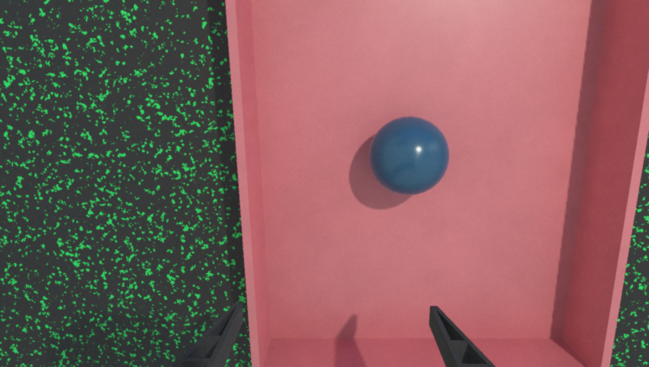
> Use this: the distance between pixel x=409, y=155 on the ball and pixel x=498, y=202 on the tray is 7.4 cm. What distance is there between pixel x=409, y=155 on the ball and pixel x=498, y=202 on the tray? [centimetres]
7.4 cm.
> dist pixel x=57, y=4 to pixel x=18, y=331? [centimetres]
19.4 cm.
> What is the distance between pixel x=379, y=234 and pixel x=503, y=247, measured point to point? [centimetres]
6.9 cm.
